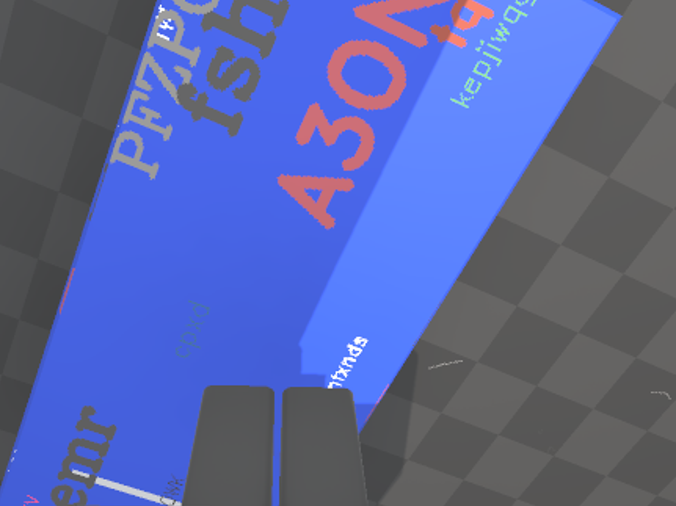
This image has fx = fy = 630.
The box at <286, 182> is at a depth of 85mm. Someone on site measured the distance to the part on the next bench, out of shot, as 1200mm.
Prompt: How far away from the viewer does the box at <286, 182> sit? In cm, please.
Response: 8.5 cm

